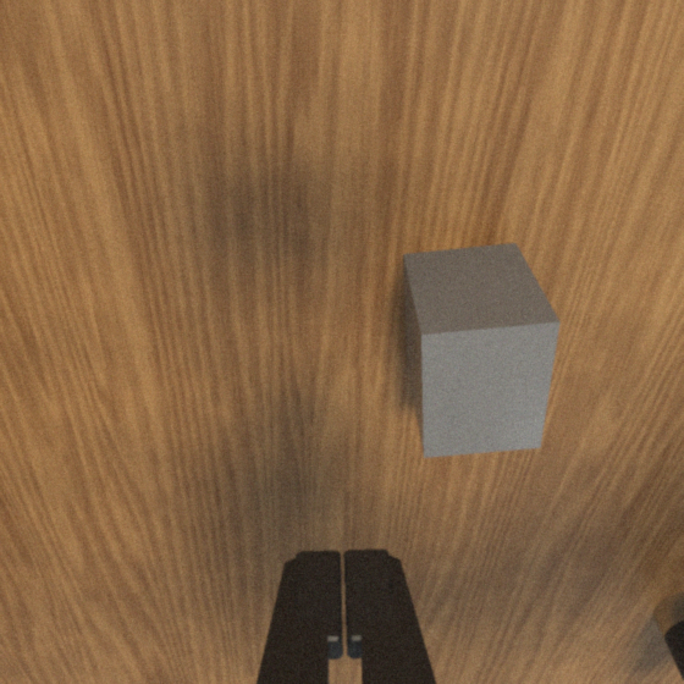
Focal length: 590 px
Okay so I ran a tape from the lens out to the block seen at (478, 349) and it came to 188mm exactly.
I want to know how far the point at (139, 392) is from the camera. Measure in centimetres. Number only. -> 26.5
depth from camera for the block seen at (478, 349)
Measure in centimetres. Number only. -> 18.8
